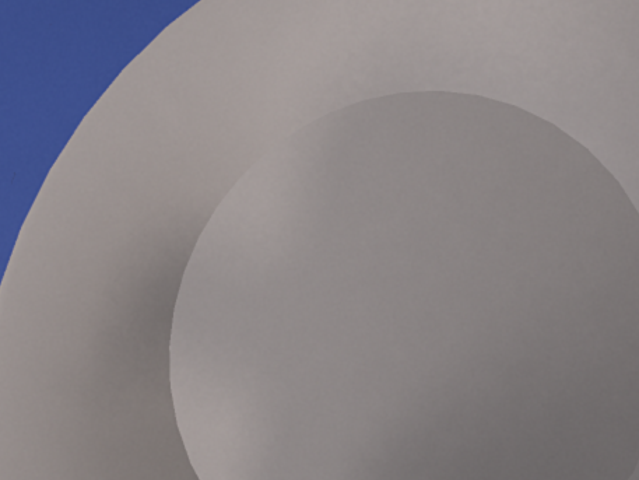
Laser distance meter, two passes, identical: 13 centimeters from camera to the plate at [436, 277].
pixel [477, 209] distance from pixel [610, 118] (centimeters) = 3.1
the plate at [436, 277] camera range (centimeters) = 13
